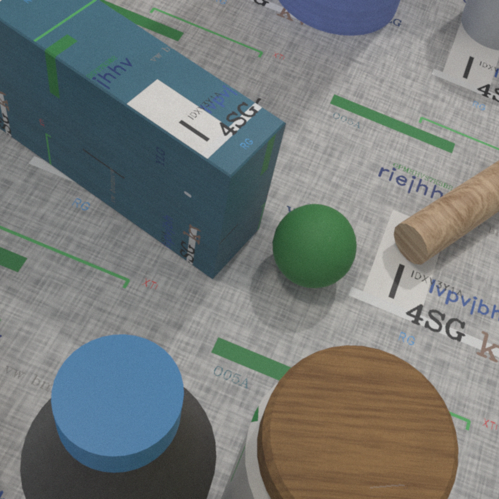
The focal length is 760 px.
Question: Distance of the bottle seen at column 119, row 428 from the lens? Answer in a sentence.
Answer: The camera sees the bottle seen at column 119, row 428 at a depth of 17.4 cm.

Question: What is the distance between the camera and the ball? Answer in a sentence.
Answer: The ball sits 36 cm from the camera.

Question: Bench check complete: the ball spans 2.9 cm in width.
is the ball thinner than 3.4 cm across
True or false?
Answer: True

